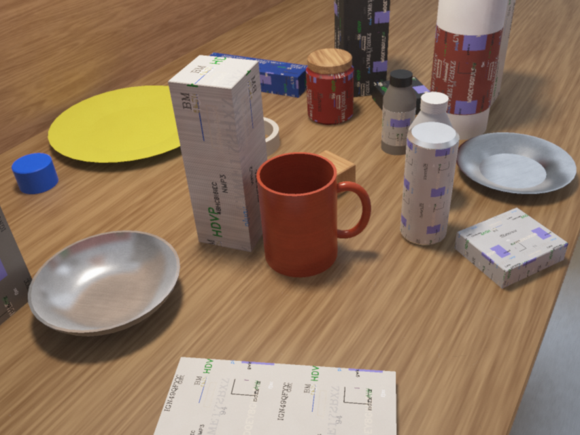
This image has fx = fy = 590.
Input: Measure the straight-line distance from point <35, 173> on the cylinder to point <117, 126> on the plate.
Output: The distance is about 18.8 cm.
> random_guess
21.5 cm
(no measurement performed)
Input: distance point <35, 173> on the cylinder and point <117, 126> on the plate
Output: Close to 18.8 cm.
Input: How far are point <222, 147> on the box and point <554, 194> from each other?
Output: Around 42.7 cm.
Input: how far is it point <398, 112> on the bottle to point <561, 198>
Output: approx 23.4 cm
